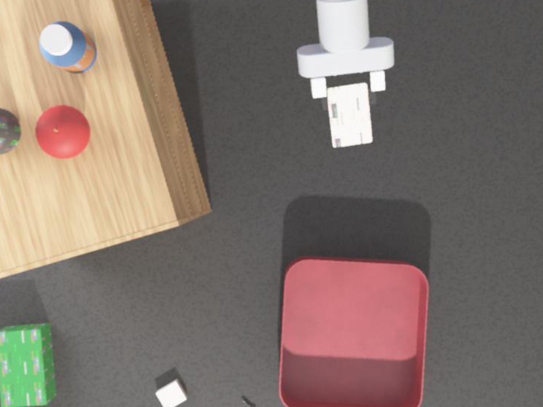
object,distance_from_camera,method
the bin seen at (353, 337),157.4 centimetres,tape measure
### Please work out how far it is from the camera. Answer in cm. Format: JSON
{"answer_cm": 157.4}

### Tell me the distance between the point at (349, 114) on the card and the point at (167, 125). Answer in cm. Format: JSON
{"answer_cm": 31.4}

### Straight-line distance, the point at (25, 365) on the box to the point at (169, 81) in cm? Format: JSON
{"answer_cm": 53.7}

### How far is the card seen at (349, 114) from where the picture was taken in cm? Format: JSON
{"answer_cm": 122.3}

